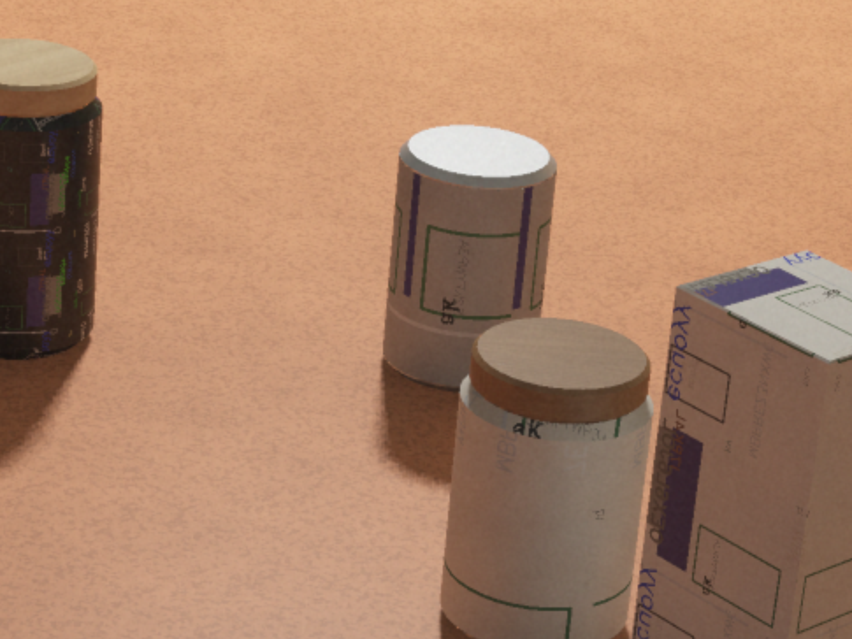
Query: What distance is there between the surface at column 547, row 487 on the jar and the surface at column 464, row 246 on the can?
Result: My estimate is 24.7 centimeters.
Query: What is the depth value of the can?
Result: Roughly 136.4 centimeters.
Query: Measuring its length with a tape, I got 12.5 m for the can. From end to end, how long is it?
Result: That 12.5 m doesn't fit this picture. I'd estimate 12.5 centimeters.
